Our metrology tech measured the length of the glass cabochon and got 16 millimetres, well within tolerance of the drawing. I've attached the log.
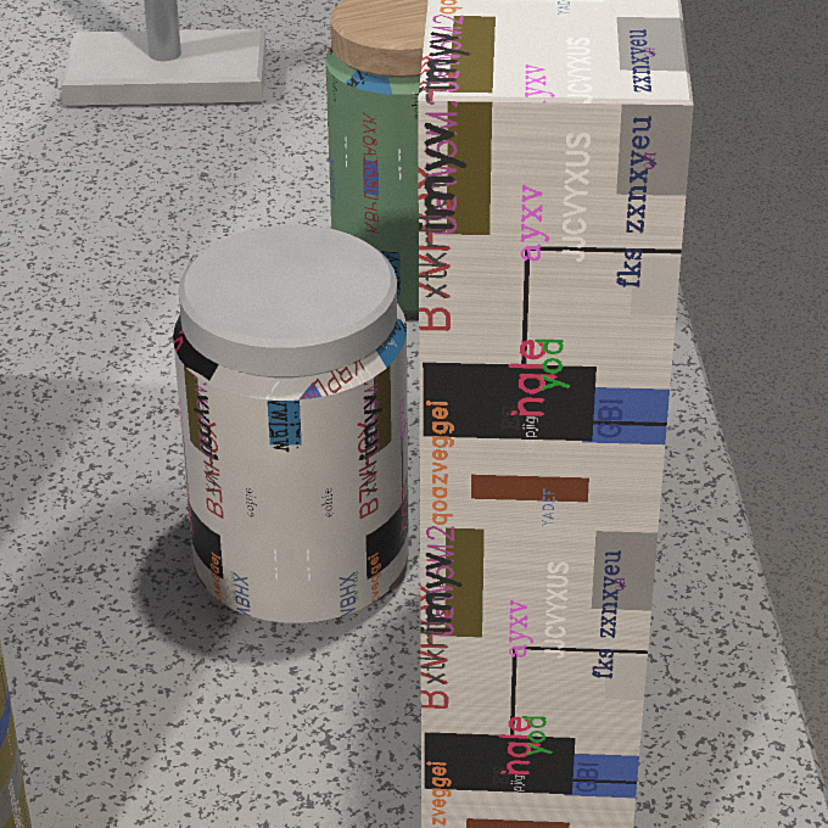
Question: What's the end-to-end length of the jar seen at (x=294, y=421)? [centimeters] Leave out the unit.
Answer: 13.5

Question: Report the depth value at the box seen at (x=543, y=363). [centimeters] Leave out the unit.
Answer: 44.9

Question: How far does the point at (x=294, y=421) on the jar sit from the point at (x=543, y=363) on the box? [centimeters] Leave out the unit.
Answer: 21.1

